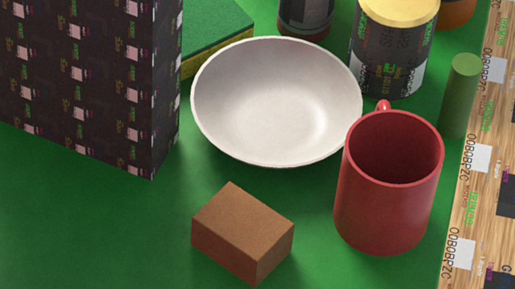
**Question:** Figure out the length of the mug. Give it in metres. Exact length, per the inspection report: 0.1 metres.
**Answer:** 0.1 metres.

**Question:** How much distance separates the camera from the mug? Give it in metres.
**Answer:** 1.09 metres.

